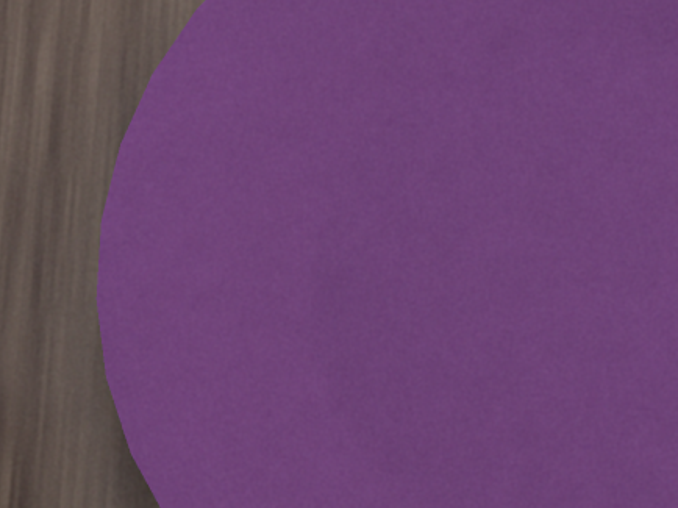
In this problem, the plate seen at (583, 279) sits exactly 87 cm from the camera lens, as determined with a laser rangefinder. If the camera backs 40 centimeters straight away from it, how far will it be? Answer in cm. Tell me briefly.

Going by the figure you gave, it's 127 centimeters.

